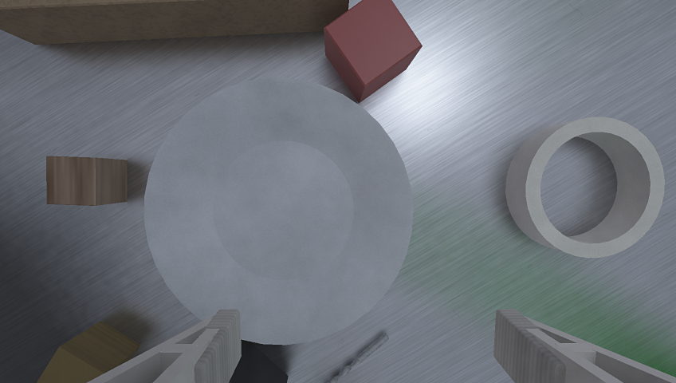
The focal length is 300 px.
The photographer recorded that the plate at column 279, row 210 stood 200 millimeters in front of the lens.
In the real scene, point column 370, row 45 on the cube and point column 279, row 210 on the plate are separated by 113 millimeters, point to point.
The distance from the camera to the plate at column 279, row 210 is 200 millimeters.
